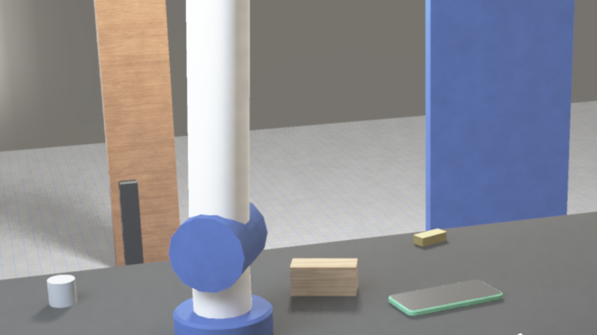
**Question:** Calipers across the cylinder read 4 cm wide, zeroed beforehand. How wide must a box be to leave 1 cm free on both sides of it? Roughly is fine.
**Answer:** 6 cm

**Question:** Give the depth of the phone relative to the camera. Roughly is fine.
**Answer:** approx. 179 cm

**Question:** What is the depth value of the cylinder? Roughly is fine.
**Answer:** approx. 180 cm

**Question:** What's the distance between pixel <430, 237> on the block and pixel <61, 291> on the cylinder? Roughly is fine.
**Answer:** approx. 64 cm

